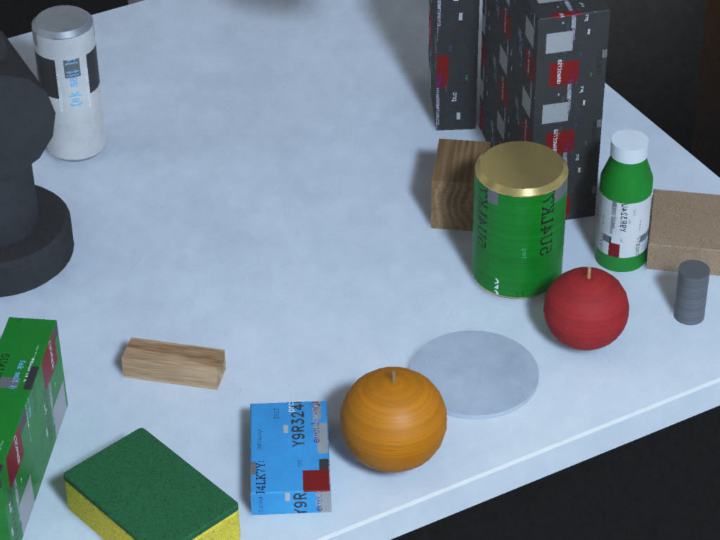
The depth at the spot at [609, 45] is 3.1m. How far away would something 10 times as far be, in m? 31m
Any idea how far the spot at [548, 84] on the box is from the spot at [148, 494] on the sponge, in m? 0.5m
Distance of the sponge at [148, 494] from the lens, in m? 1.5m
